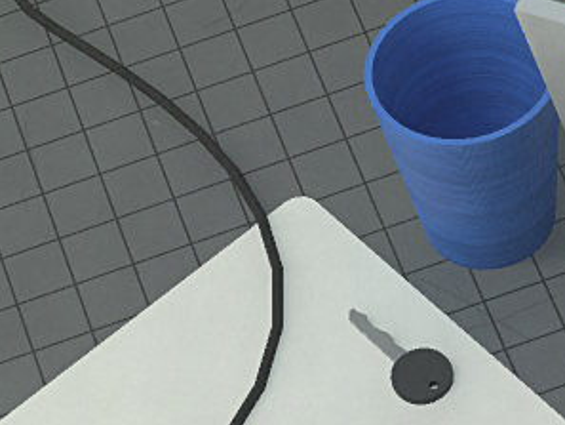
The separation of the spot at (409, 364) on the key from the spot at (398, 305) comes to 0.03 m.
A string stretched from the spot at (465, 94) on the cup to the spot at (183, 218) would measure 0.12 m.
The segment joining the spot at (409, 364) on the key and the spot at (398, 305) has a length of 0.03 m.
